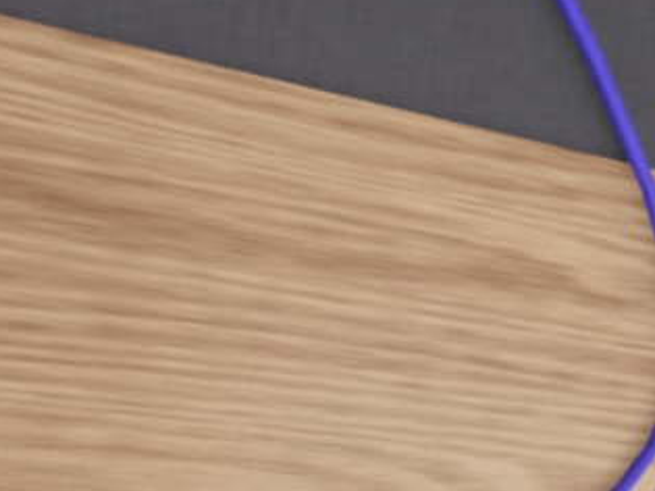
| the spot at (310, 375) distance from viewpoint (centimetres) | 25 |
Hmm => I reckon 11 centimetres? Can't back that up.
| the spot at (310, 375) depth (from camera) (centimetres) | 25 |
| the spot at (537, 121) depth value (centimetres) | 26 |
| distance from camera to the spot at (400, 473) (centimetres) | 27 |
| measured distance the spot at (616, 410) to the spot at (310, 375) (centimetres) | 11 |
